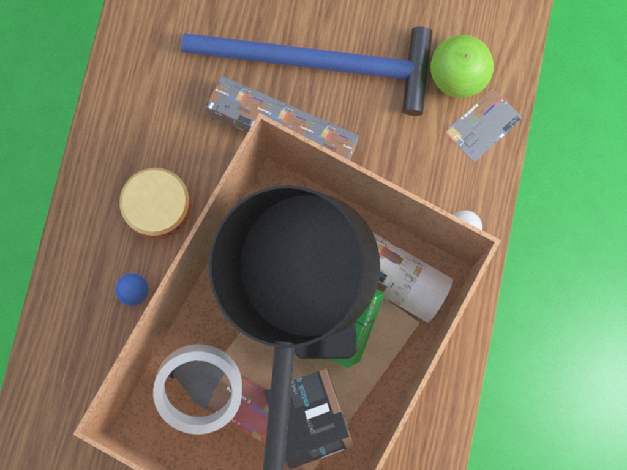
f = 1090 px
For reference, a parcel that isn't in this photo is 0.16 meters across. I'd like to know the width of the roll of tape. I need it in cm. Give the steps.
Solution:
Distance from the camera ≈ 118.8 cm
Opposite edges: (153, 389), (241, 389)
Apparent span = 241 - 153 = 88 px
Physical span = distance from the camera × apparent span / focal length = 118.8 × 88 / 1090 = 9.6 cm
